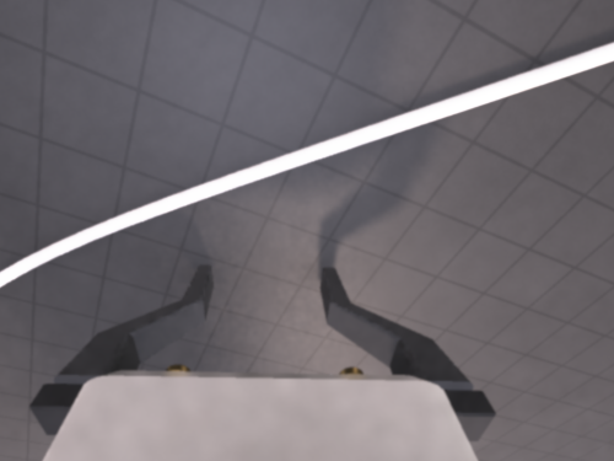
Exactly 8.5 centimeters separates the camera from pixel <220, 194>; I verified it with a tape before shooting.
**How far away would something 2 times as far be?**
17 centimeters

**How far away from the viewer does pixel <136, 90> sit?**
6.8 centimeters

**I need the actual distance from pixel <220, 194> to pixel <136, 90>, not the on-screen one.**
3.1 centimeters

